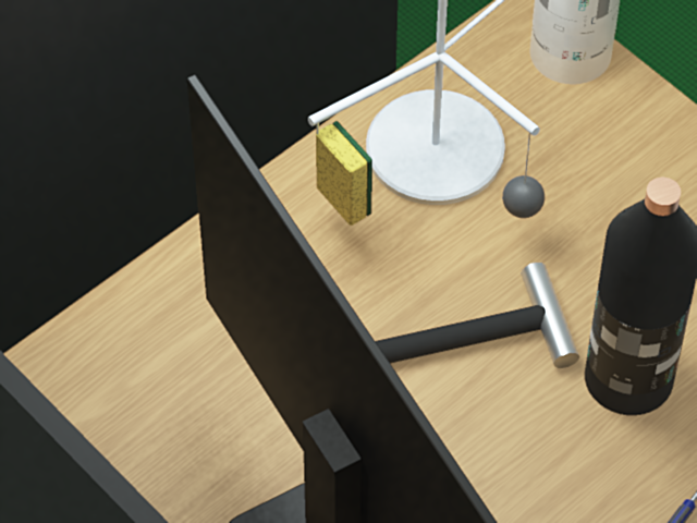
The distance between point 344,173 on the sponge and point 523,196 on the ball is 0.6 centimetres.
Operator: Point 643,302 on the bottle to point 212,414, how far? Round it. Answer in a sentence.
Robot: It comes to 44 centimetres.
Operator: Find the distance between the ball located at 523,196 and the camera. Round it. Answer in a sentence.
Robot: Its depth is about 237 centimetres.
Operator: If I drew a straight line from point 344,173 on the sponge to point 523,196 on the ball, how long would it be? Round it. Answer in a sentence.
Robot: About 18 centimetres, going by the photo. Is 0.6 centimetres a typo?
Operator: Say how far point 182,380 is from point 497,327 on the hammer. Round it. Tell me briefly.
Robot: approx 31 centimetres
